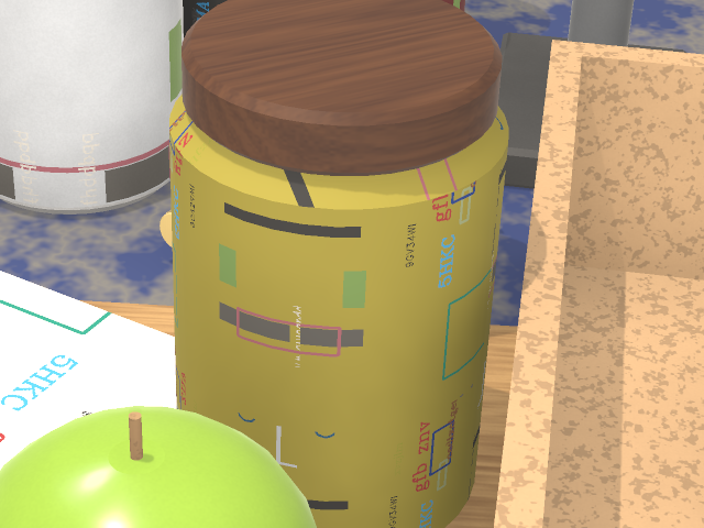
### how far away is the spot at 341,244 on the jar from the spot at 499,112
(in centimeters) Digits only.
5.7

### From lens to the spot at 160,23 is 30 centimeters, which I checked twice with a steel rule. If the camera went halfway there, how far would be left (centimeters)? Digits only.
15

